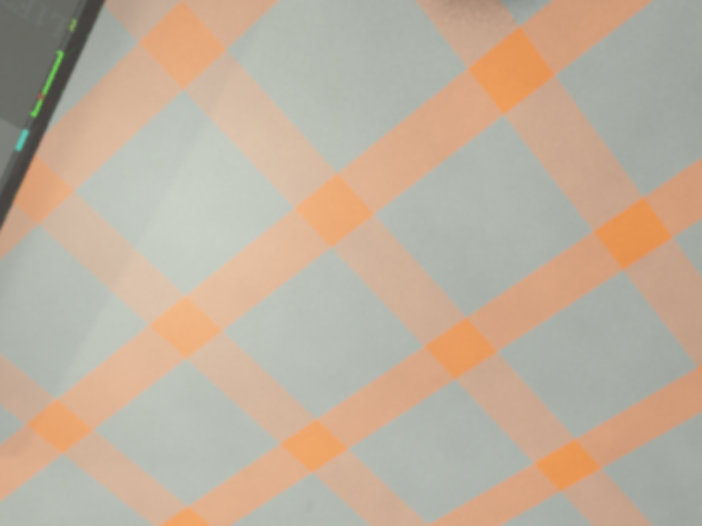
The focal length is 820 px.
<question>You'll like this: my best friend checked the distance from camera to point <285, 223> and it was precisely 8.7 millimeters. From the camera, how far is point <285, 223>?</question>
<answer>8.7 millimeters can't be right. It looks like about 207 millimeters.</answer>
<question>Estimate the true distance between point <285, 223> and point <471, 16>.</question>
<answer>65 millimeters</answer>
